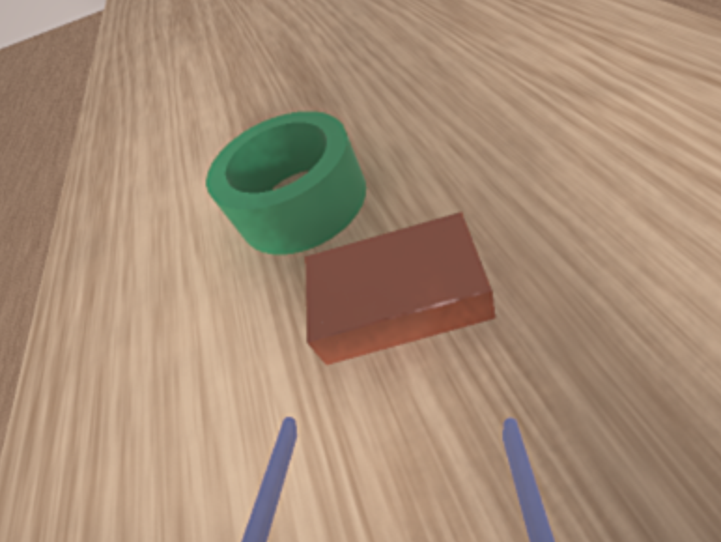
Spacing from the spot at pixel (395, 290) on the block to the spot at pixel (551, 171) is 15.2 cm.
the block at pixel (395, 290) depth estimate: 23 cm
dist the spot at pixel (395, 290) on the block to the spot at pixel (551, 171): 15.2 cm
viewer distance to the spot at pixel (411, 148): 34.3 cm
